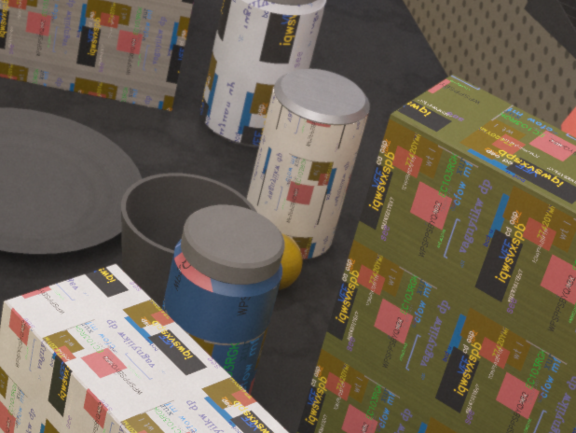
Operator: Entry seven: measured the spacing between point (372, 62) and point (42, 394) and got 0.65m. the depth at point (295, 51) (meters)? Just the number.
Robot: 1.038
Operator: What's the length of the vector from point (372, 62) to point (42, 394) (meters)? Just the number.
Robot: 0.65
